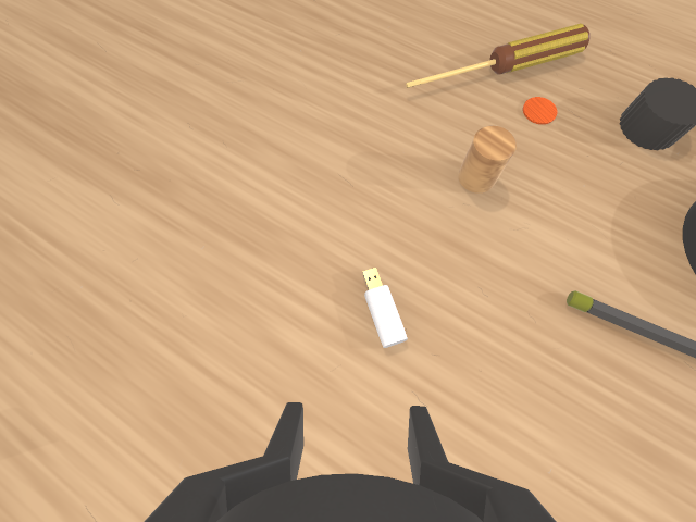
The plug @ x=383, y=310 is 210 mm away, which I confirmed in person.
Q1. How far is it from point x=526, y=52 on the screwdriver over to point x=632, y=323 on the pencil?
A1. About 190 mm.

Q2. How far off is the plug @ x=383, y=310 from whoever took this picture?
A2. 210 mm.

